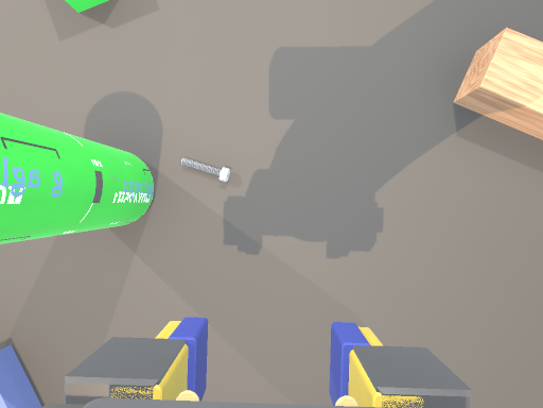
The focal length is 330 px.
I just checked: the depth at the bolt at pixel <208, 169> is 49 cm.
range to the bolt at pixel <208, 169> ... 49 cm
